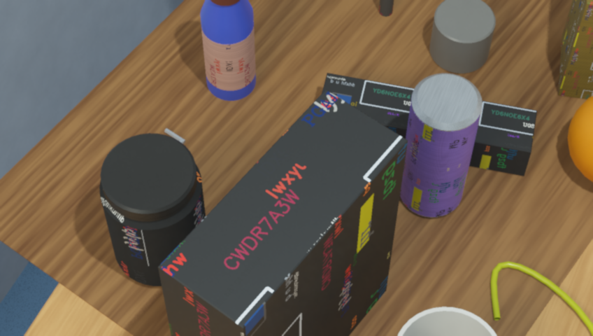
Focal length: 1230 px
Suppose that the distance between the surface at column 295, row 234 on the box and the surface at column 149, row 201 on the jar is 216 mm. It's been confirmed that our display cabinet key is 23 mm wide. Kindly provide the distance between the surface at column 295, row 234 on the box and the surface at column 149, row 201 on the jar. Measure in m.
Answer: 0.216 meters
